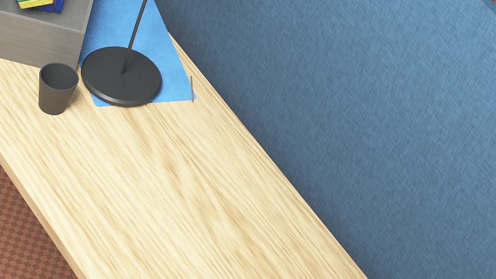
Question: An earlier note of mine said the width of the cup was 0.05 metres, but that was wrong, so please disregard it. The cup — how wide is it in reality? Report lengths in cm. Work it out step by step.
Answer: Distance ≈ 333.4 cm
Opposite edges: (38, 88), (75, 88)
Span in the image = 75 - 38 = 37 px
Focal length ≈ 1710 px
Real span = distance * span in the image / focal length = 333.4 * 37 / 1710 = 7.2 cm
